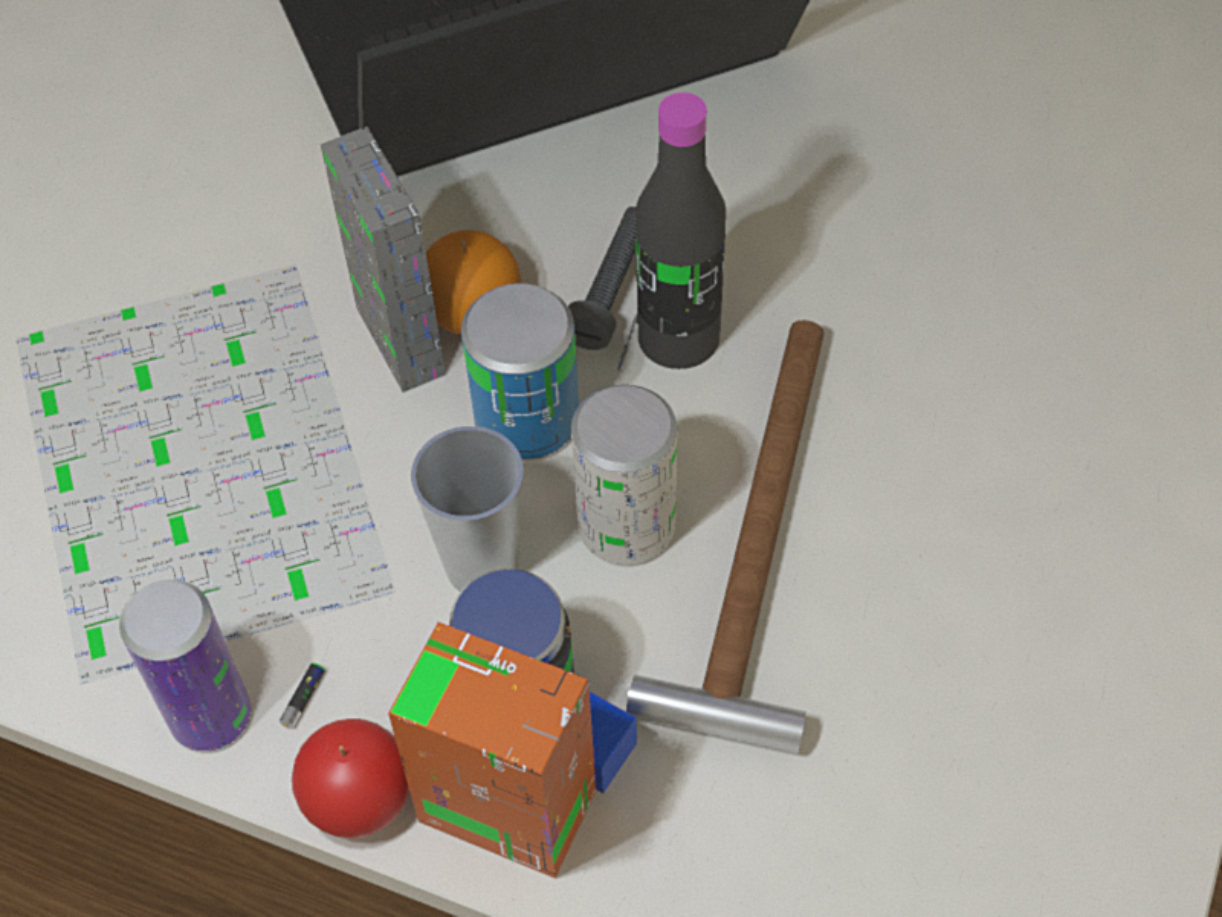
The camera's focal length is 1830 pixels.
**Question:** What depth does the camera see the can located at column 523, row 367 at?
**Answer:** Estimated at 1177 millimeters.

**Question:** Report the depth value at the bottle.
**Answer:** The depth is 1192 millimeters.

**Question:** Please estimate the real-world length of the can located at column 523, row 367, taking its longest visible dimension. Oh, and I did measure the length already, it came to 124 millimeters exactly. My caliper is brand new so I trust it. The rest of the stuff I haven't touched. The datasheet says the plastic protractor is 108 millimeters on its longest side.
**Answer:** 124 millimeters end to end.

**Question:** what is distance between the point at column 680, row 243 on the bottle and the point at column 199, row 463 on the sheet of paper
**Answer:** Straight line: 369 millimeters.

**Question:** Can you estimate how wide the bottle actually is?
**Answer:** 58 millimeters wide.

